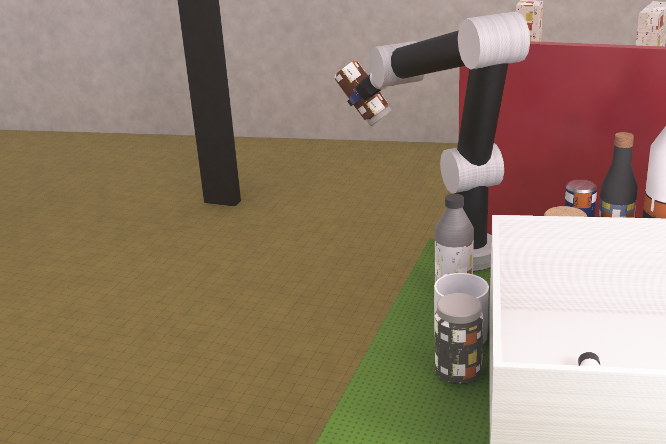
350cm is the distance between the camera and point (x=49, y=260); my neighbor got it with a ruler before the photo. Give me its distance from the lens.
350cm

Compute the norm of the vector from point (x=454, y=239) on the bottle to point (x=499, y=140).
52cm

